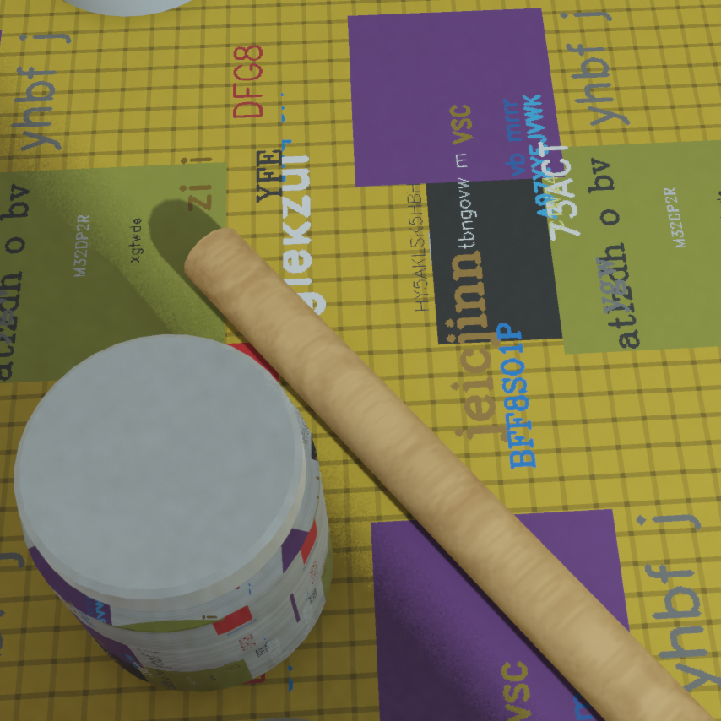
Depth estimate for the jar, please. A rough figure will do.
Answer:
The jar sits about 33 cm away.
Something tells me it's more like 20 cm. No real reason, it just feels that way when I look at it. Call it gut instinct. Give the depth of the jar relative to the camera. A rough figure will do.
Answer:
Around 33 cm.
